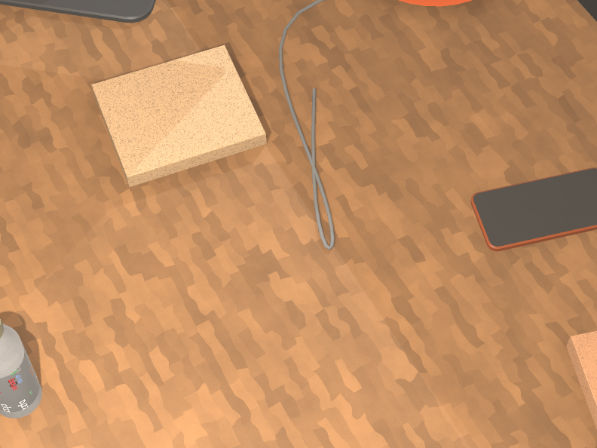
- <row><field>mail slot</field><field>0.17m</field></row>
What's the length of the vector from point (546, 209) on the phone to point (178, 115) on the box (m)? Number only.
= 0.41
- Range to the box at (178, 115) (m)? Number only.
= 1.34
